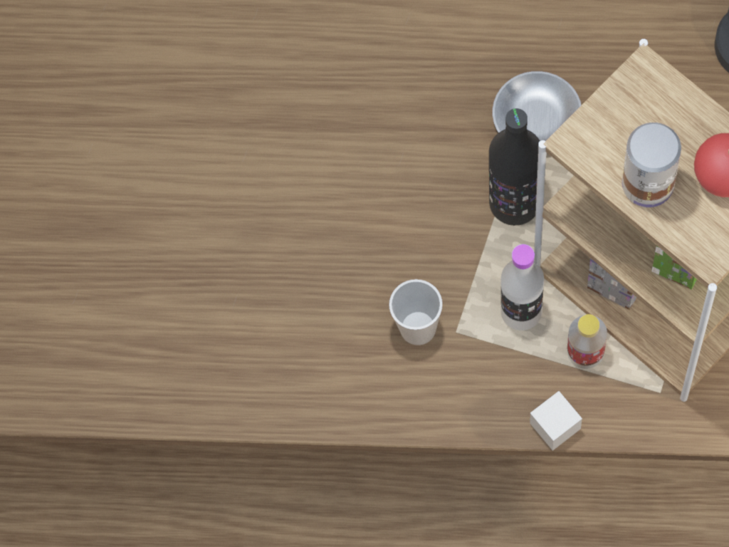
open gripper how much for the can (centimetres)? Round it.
6cm
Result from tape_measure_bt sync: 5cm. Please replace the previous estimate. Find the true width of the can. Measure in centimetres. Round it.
5cm
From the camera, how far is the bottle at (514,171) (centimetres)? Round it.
249cm
